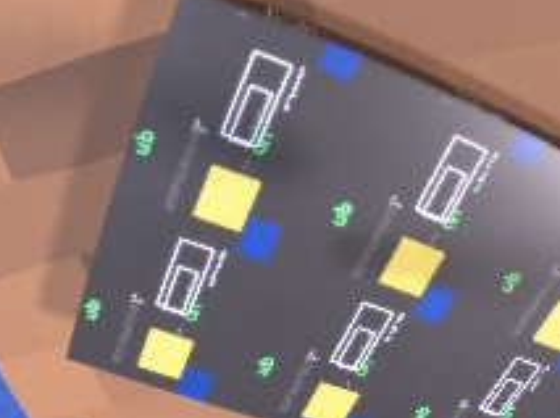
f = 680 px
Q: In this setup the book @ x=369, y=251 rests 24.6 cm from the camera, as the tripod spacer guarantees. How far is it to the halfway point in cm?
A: 12.3 cm
